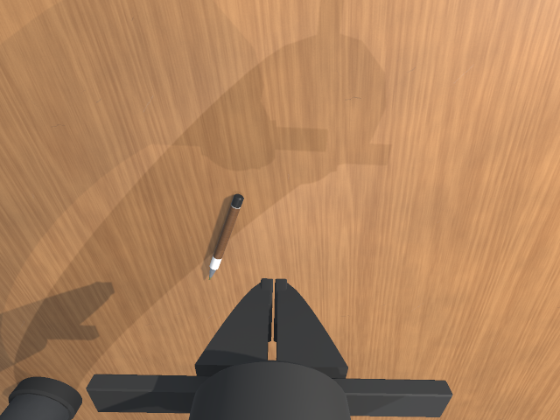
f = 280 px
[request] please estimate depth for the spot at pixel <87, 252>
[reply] 28.9 centimeters
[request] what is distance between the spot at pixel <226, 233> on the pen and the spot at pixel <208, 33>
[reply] 15.8 centimeters
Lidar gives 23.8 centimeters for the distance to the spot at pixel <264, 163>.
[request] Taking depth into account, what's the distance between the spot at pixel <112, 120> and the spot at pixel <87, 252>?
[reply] 14.6 centimeters
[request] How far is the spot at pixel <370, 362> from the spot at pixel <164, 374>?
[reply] 27.7 centimeters
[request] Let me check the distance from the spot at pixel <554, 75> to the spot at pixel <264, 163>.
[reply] 21.9 centimeters
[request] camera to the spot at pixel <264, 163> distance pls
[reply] 23.8 centimeters
